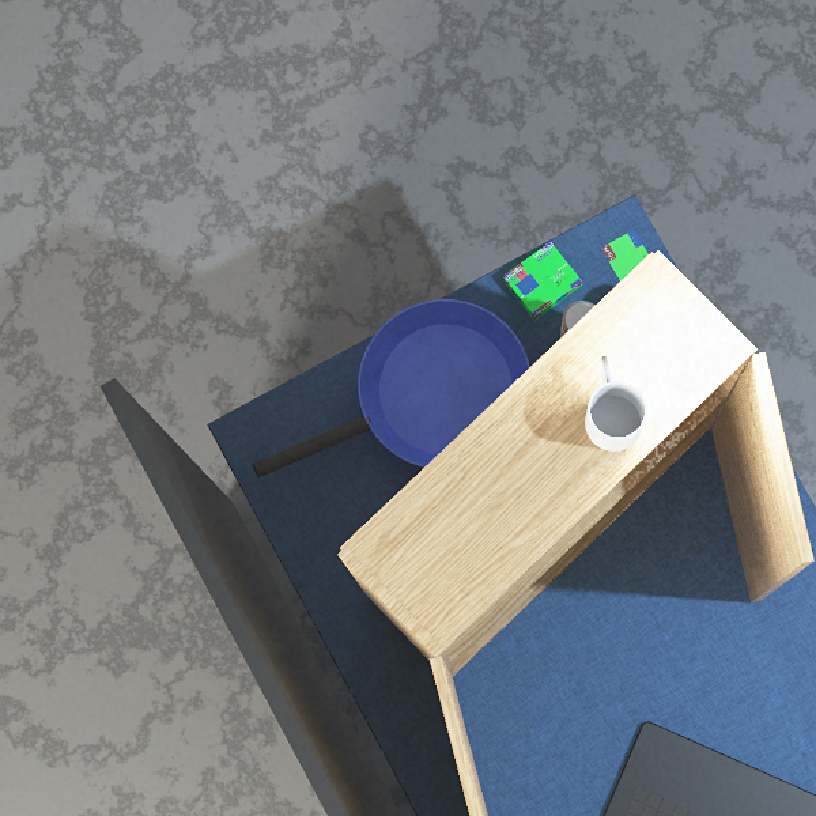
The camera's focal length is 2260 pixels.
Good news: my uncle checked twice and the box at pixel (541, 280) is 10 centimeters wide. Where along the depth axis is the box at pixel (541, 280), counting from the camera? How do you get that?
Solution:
Actual size ≈ 10.0 cm (given)
Endpoints: (518, 298), (566, 263)
Size in pixels = √((566 - 518)² + (298 - 263)²) = 59 px
Distance from the camera = focal length × actual size / size in pixels = 2260 × 10.0 / 59 = 383.1 cm
